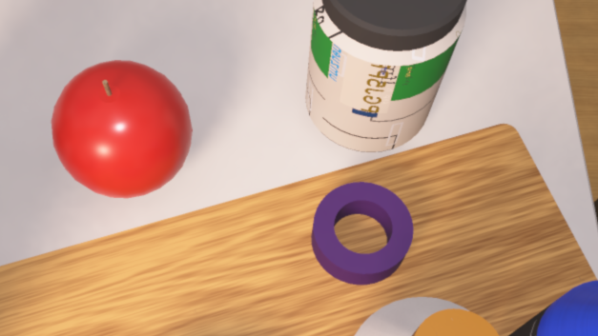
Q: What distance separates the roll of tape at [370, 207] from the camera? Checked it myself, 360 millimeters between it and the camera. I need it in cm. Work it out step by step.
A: Depth ≈ 36.0 cm (your figure)
No estimate is needed, so the answer is 36.0 cm.
